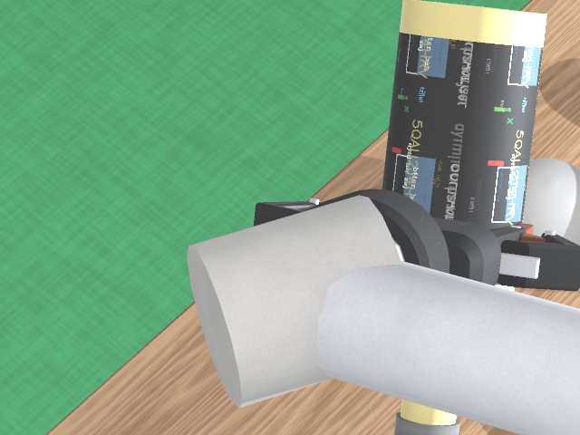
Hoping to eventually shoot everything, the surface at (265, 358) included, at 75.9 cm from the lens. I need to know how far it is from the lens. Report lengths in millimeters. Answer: ~642 mm.
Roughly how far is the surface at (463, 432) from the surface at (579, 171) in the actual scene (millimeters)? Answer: ~169 mm.
